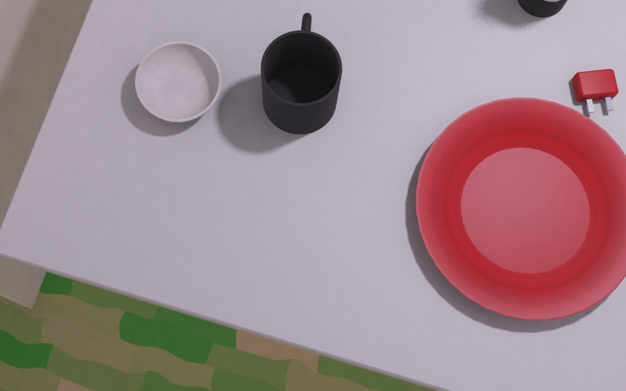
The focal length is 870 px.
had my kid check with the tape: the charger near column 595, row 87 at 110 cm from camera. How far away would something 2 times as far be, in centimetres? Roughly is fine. 220 cm.
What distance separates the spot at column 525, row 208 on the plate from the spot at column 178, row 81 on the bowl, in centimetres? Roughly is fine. Around 46 cm.
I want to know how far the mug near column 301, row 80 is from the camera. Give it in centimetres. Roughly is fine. Around 111 cm.
